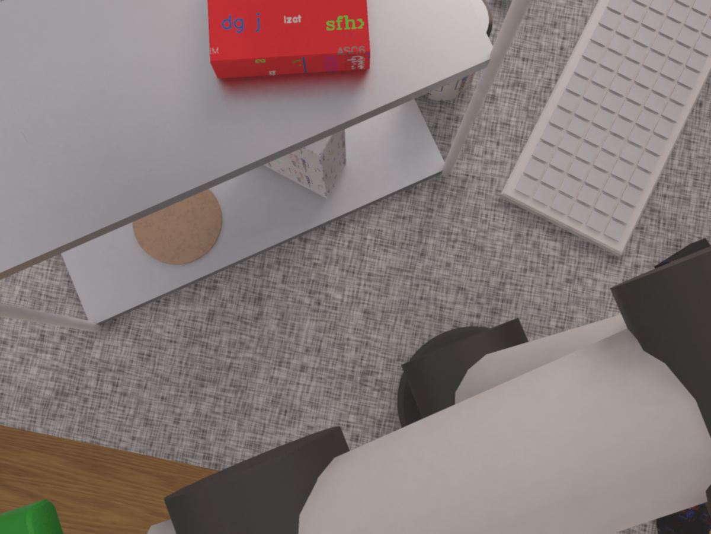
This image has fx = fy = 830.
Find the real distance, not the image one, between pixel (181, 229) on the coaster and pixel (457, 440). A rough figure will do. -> Approximately 0.47 m
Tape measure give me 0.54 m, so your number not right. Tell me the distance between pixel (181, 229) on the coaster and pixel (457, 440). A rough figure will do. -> 0.54 m
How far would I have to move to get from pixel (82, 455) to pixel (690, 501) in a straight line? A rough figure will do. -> Approximately 1.47 m
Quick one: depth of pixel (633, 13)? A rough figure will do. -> Approximately 0.94 m
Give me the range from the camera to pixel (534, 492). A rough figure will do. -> Approximately 0.42 m
